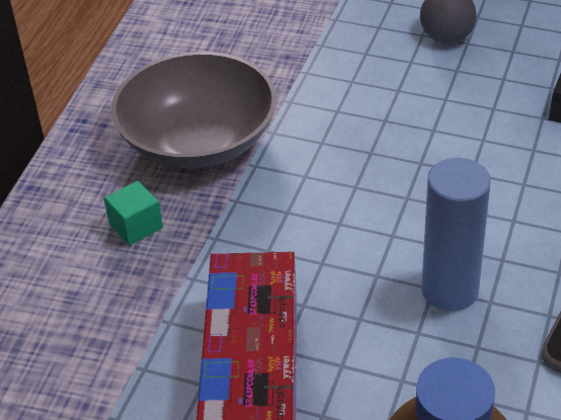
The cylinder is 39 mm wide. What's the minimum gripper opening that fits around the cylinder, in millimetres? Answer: The physical width of the cylinder comes out to 39 mm.
